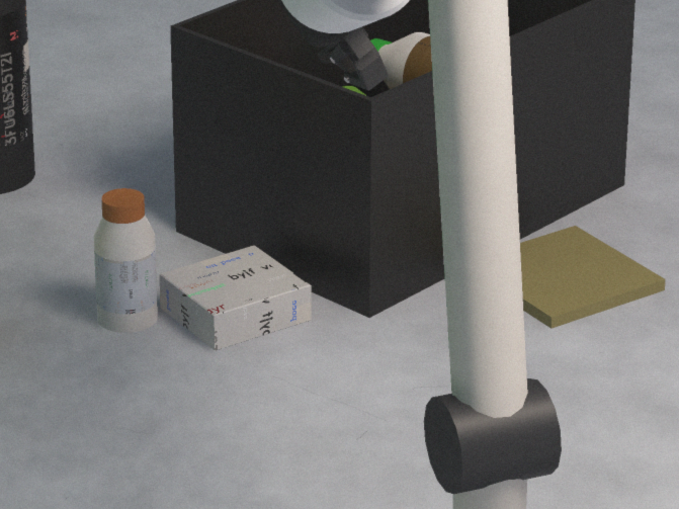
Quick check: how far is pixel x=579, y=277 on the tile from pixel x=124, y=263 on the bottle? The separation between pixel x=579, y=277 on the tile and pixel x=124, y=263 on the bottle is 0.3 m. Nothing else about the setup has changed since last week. 0.3 m
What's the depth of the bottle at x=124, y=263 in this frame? 1.61 m
